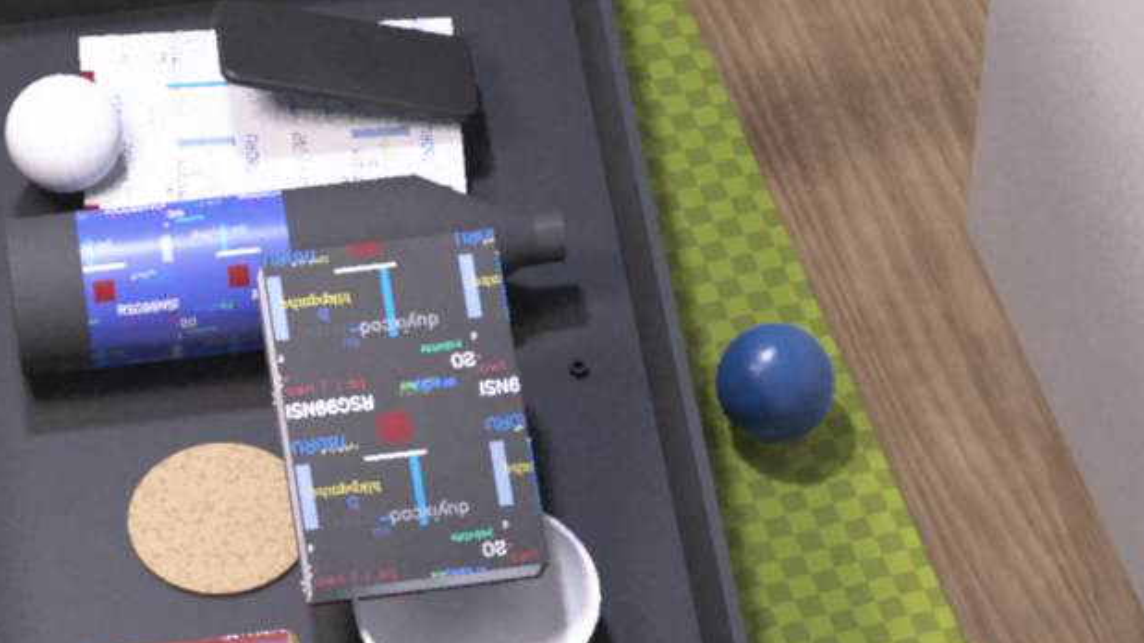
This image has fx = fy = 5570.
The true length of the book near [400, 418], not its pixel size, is 0.19 meters.
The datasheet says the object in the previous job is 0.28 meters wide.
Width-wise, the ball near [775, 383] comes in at 0.07 meters.
